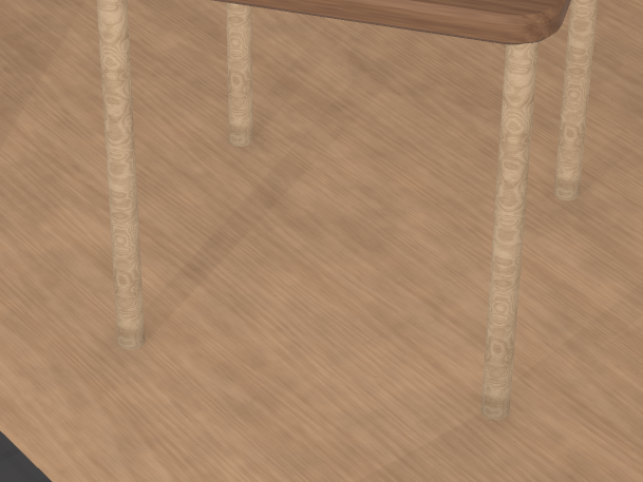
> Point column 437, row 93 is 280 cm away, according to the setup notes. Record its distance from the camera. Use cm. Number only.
280
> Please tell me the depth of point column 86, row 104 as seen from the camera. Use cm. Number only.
277
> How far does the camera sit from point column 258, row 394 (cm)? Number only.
234
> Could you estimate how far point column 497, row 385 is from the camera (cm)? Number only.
228
